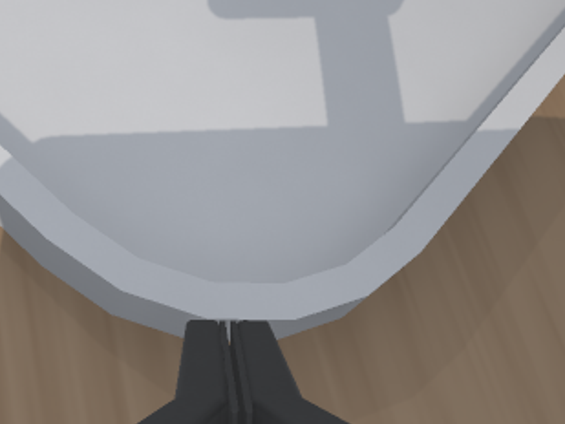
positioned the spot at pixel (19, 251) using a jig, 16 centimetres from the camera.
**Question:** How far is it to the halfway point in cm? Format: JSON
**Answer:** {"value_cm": 8}

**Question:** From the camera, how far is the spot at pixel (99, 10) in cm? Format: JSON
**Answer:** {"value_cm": 19.1}

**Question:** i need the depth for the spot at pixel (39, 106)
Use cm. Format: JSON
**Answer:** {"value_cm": 17.3}

